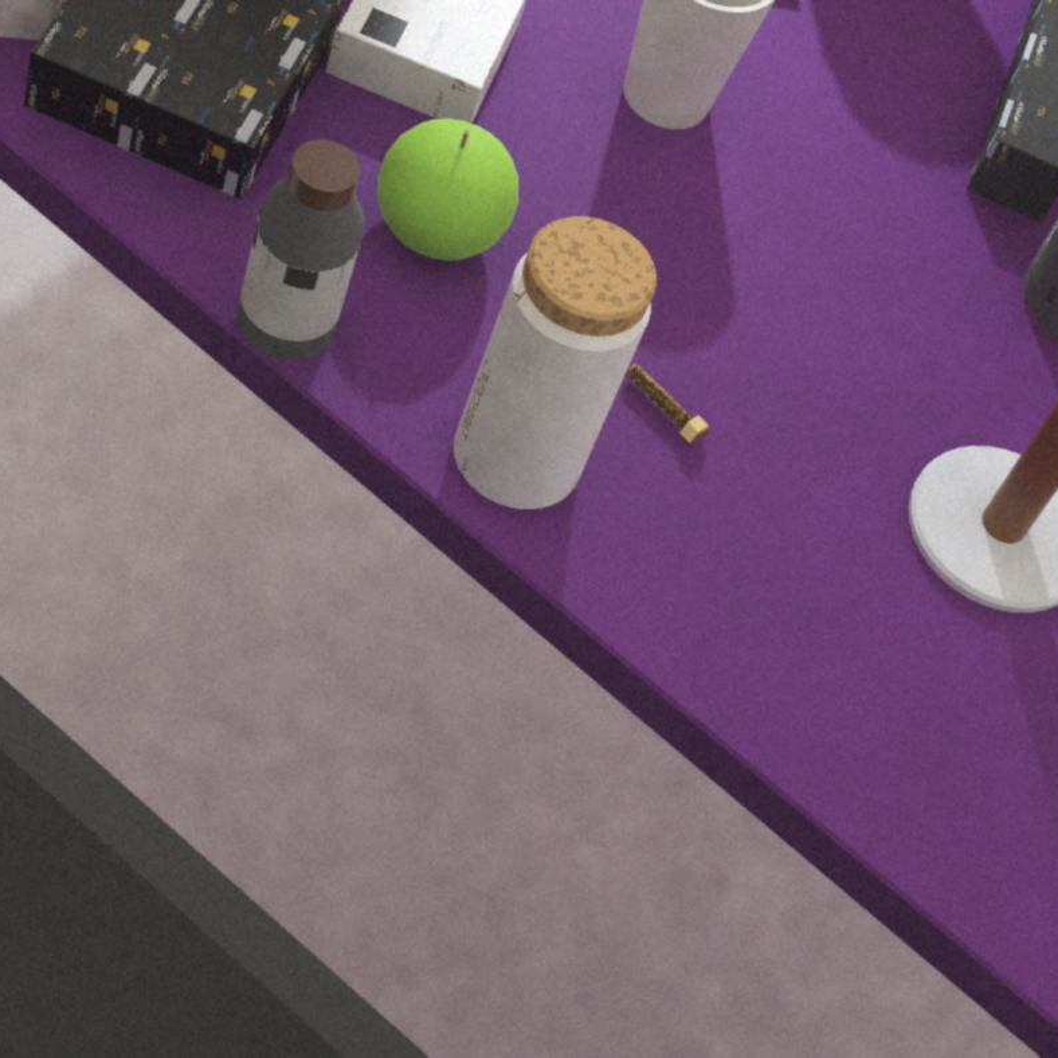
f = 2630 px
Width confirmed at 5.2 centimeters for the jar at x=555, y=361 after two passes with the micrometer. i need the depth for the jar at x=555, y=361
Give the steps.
Real size ≈ 5.2 cm (as stated)
Edge pixels: (492, 336), (617, 390)
Size in the image = √((617 - 492)² + (390 - 336)²) = 136 px
Distance = focal length × real size / size in the image = 2630 × 5.2 / 136 = 100.6 cm
